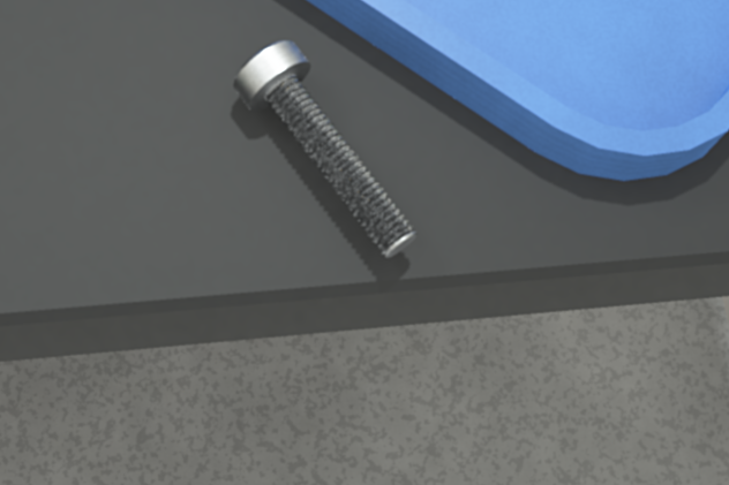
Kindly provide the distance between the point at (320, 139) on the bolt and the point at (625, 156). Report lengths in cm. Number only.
6.1
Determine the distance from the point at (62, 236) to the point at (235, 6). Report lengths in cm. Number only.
6.2
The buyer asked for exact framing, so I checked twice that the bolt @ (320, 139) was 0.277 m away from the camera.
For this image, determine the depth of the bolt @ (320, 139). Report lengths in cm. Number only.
27.7
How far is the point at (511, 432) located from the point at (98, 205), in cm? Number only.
65.4
